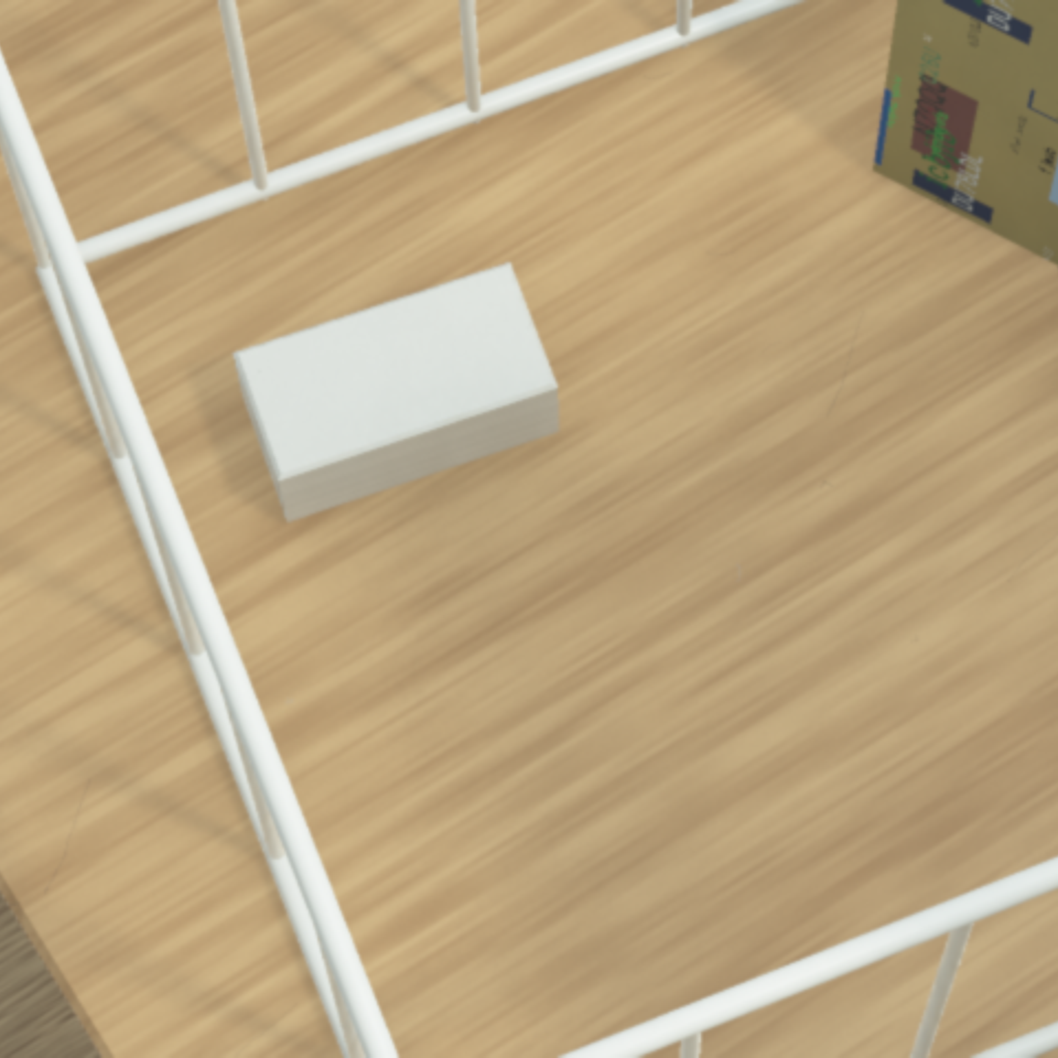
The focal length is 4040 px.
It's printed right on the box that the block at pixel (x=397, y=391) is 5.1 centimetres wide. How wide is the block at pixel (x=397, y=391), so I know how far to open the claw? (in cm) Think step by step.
Real size: about 5.1 cm (given)
No estimate is needed, so the answer is 5.1 cm.
